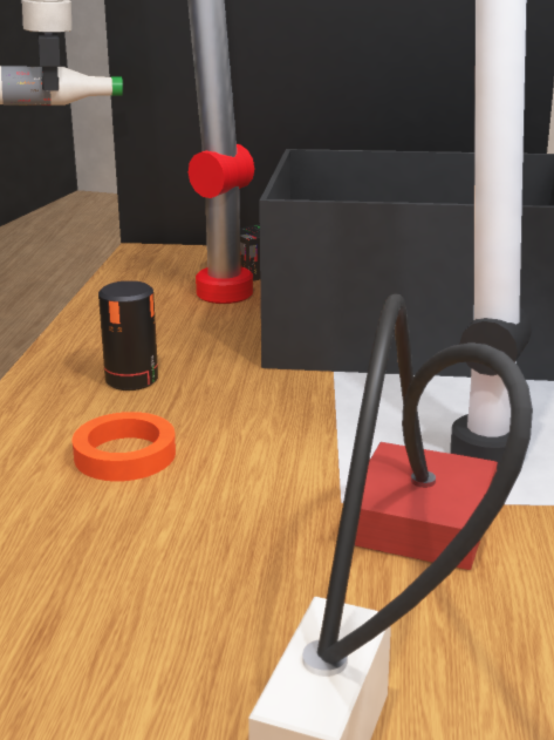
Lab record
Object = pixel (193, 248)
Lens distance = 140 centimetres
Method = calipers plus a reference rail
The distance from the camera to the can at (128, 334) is 94.2 centimetres.
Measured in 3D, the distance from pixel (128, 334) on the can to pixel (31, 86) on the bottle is 48.4 centimetres.
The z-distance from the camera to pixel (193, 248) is 140 centimetres.
